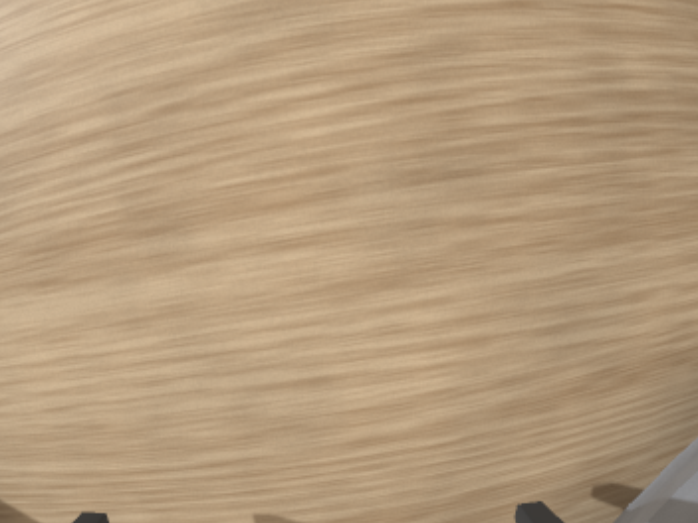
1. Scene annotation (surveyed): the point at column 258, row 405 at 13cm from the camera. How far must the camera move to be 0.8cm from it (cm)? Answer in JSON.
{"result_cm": 12.2}
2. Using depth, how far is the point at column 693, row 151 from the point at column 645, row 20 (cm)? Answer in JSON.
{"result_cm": 4}
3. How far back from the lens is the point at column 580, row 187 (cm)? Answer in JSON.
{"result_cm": 12.4}
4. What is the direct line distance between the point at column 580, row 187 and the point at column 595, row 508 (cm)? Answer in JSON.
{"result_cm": 11.6}
